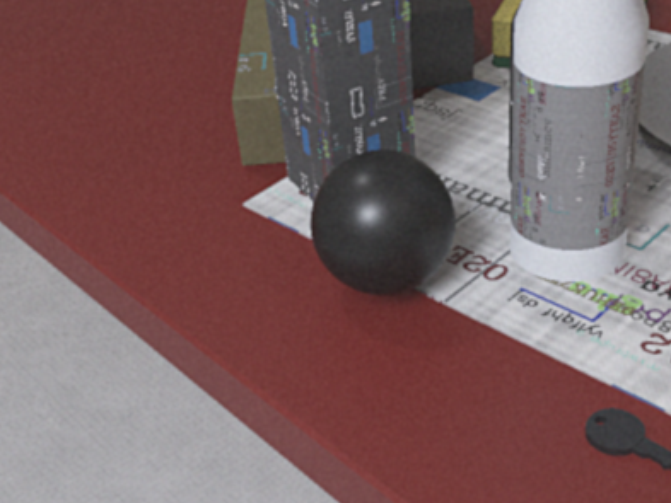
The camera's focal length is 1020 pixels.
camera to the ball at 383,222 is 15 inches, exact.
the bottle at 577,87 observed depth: 14.4 inches.
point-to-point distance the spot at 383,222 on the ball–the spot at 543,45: 3.3 inches.
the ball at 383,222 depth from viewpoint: 15 inches.
